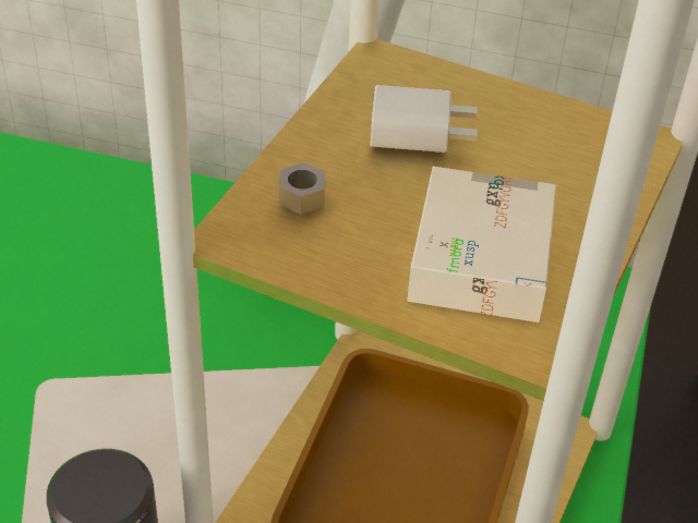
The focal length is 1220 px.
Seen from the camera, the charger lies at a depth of 28 inches.
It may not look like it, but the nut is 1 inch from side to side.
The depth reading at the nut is 28.1 inches.
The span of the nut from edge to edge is 1 inch.
